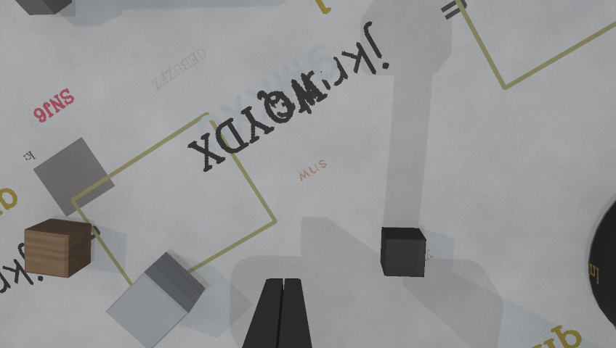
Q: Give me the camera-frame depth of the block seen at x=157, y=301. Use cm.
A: 17.5 centimeters
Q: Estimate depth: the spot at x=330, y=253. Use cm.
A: 19.3 centimeters
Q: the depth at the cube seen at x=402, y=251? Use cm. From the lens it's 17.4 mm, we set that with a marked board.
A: That 17.4 mm doesn't fit this picture. I'd estimate 17.4 centimeters.
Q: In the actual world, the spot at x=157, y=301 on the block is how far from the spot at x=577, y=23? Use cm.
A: 20.3 centimeters
